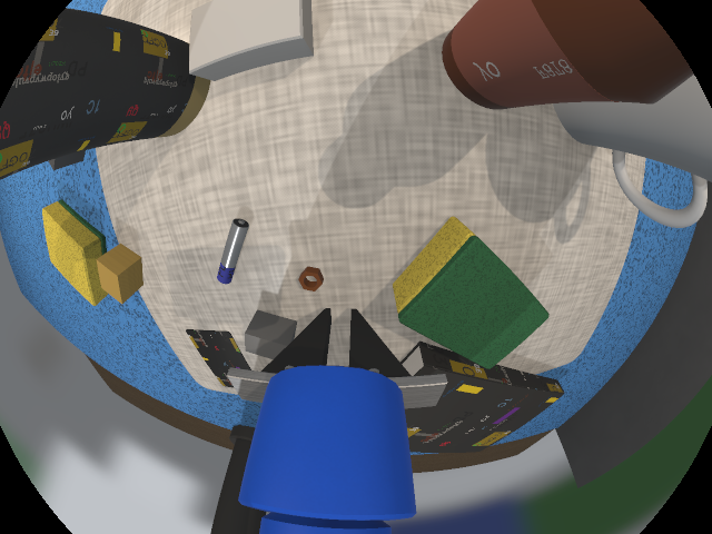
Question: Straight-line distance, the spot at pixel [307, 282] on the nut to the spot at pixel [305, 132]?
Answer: about 3.4 inches

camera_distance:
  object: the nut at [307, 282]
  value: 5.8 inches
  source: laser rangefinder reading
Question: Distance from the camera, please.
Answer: 5.8 inches

